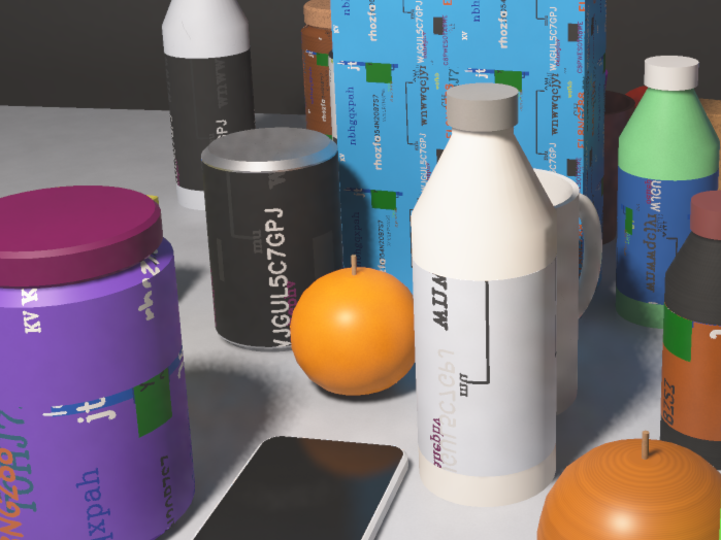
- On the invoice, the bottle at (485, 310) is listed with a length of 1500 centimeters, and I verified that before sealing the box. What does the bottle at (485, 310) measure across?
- approximately 6 centimeters
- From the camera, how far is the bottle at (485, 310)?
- approximately 50.6 centimeters
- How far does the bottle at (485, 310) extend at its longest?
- Roughly 18.3 centimeters. The 1500 centimeters figure must have the wrong number or unit.
